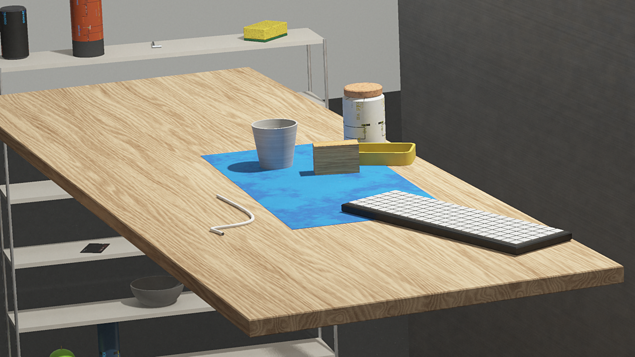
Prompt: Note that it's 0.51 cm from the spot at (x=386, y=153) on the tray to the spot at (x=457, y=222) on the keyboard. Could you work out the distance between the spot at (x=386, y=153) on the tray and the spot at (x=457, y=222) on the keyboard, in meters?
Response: About 0.51 m, going by the photo. Is 0.51 cm a typo?

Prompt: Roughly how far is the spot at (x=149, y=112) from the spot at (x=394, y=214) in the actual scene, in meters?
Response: 1.07 m.

